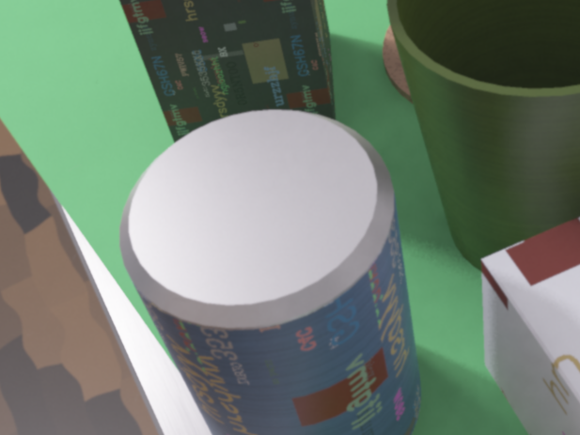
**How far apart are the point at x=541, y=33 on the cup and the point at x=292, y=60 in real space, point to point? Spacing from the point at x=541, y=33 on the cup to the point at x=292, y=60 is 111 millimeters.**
111 millimeters.

